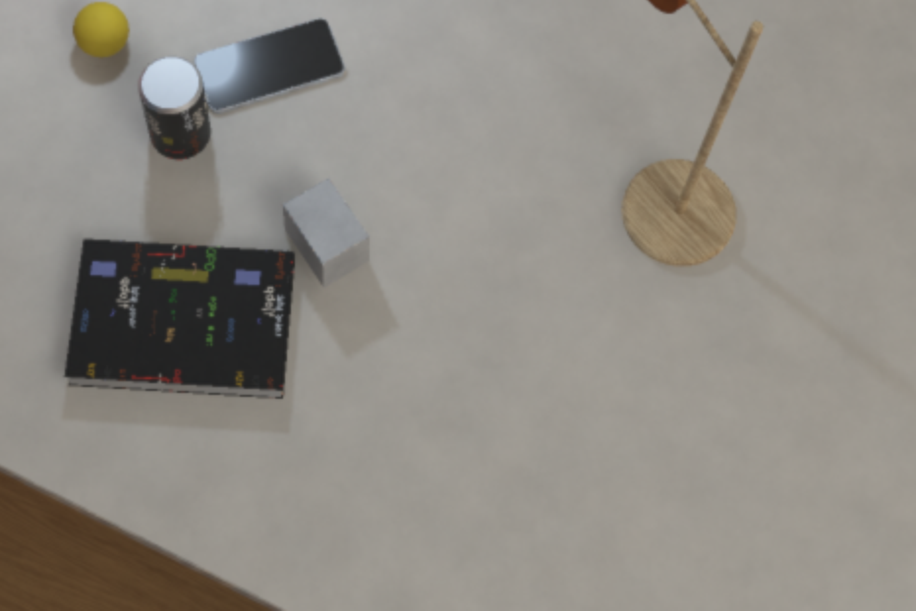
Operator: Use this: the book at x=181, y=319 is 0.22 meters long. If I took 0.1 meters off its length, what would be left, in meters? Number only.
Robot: 0.12
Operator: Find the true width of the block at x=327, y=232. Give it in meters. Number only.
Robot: 0.07
